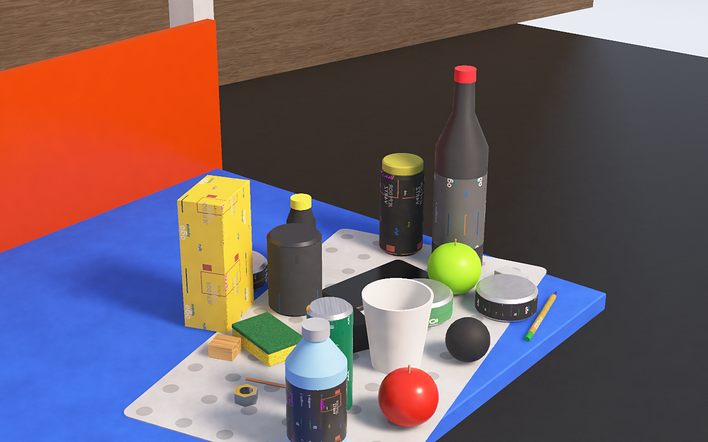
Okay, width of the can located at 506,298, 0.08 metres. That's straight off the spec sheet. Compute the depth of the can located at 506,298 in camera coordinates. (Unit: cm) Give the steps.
True span = 8.0 cm, as given
Edge pixels: (475, 296), (537, 300)
Span in the image = √((537 - 475)² + (300 - 296)²) = 62 px
Focal length ≈ 1130 px
Distance = focal length × true span / span in the image = 1130 × 8.0 / 62 = 145.8 cm
